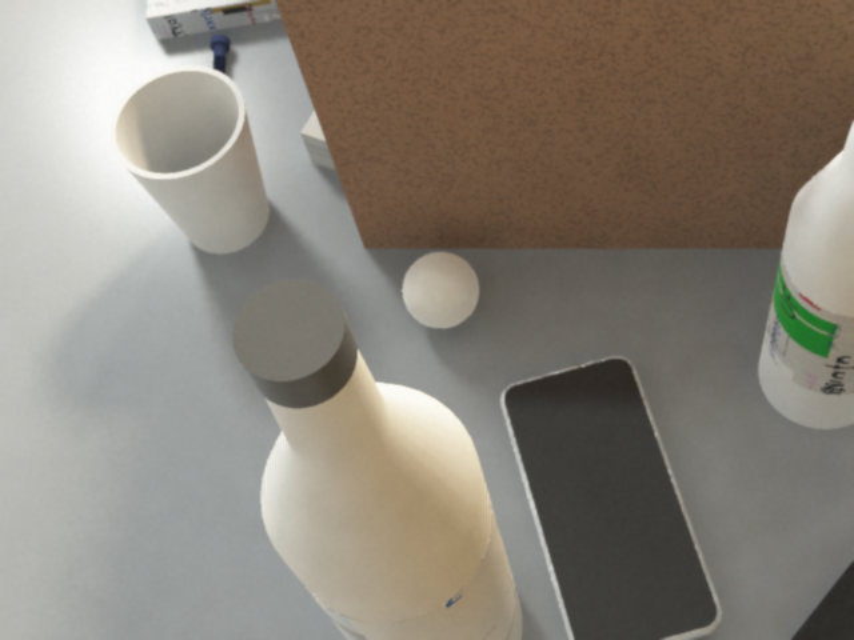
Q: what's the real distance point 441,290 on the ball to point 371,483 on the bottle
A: 26.1 cm
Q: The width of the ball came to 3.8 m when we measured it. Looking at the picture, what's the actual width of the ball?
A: It looks closer to 3.8 cm, so I'd double-check that 3.8 m.
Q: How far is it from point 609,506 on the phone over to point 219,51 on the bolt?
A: 37.2 cm
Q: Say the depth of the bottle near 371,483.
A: 37.4 cm
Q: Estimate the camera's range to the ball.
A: 62.6 cm
